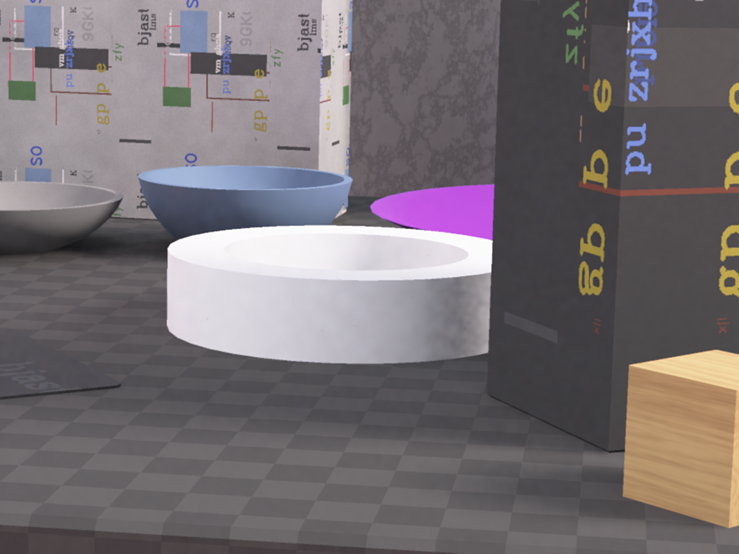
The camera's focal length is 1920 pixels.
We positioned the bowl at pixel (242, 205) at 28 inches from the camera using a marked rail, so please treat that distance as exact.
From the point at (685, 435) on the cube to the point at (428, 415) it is 3.9 inches.
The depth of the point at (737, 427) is 15.6 inches.
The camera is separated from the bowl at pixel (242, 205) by 28 inches.
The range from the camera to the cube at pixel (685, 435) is 15.9 inches.
